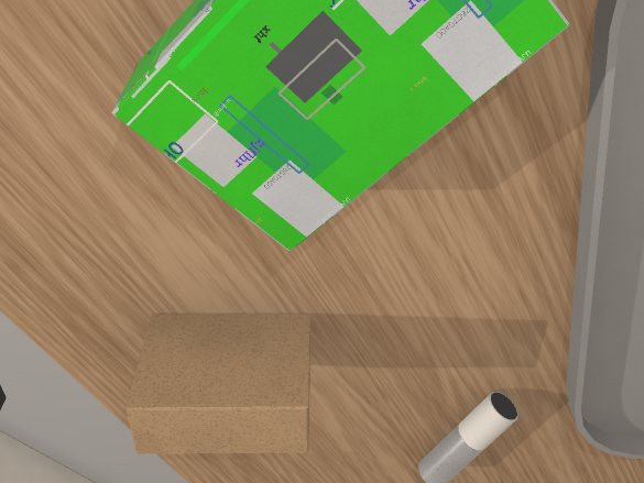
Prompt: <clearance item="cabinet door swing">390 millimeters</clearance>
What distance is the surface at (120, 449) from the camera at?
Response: 1592 millimeters

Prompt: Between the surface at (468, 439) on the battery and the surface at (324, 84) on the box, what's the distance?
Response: 223 millimeters

